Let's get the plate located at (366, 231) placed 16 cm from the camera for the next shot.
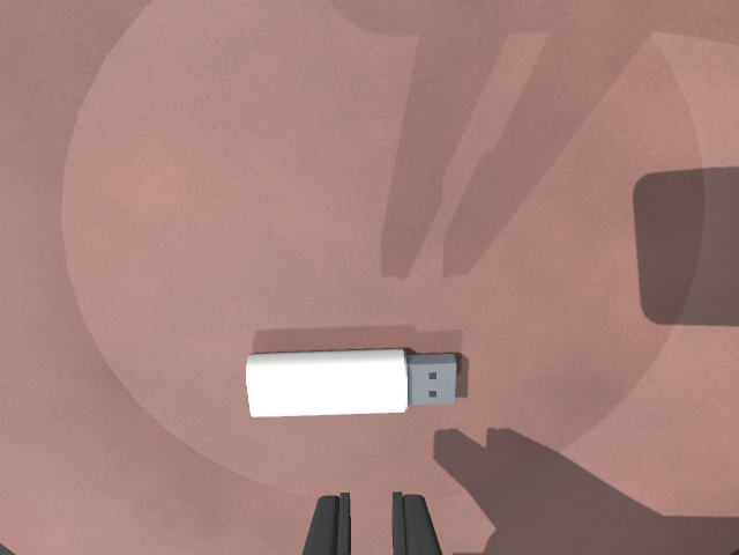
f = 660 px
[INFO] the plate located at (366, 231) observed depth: 15 cm
